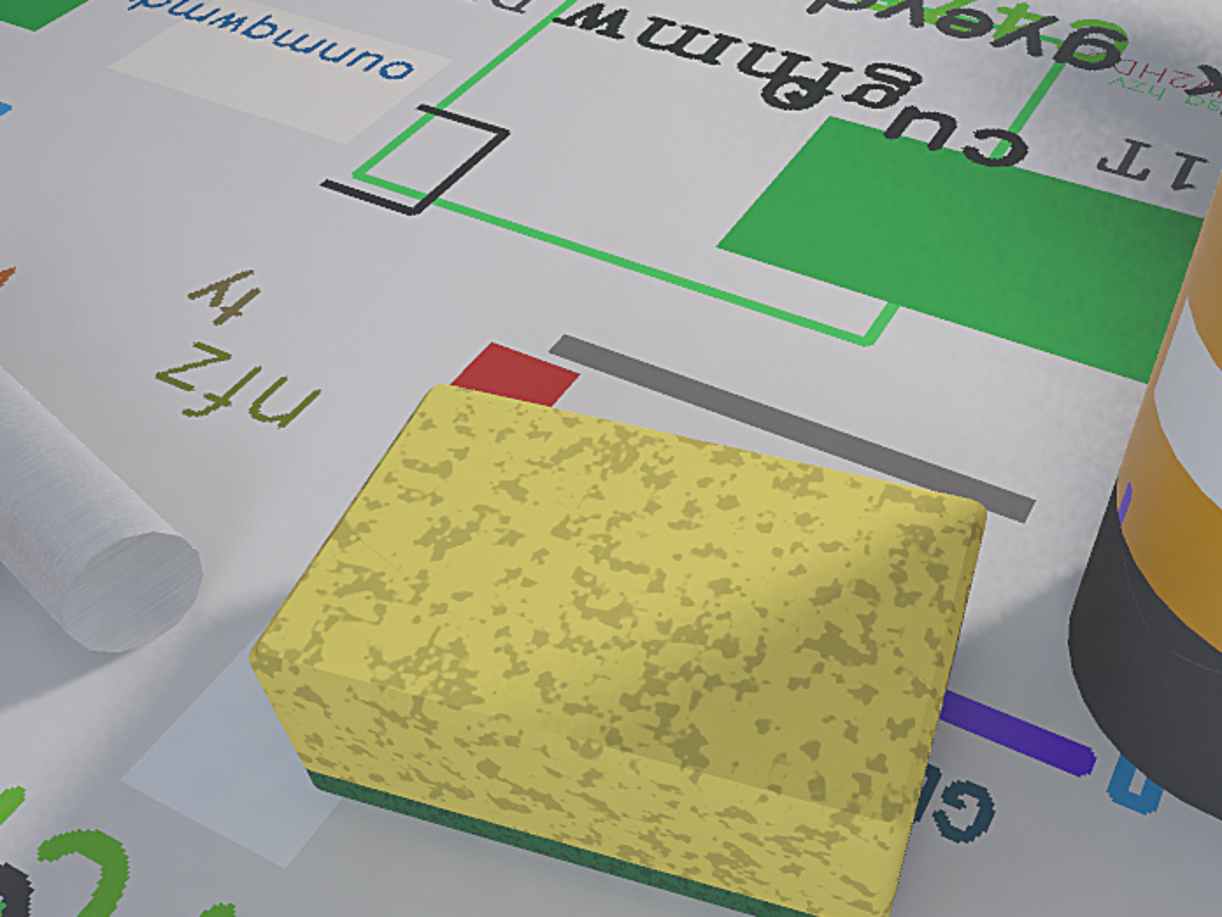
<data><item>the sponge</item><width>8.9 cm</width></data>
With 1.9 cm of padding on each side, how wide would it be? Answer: 12.7 cm
